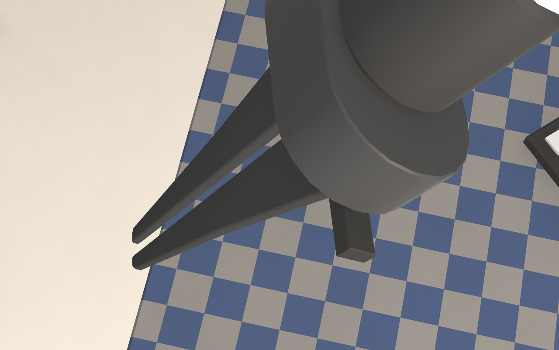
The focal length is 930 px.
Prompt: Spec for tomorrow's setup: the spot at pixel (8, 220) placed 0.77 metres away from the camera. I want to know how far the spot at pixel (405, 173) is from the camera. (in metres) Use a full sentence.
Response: The camera sees the spot at pixel (405, 173) at a depth of 0.251 m.

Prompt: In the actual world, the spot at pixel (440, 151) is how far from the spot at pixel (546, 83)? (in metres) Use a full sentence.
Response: In the real scene, the spot at pixel (440, 151) and the spot at pixel (546, 83) are separated by 0.512 m, point to point.

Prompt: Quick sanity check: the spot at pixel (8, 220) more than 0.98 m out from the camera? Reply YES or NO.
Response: YES

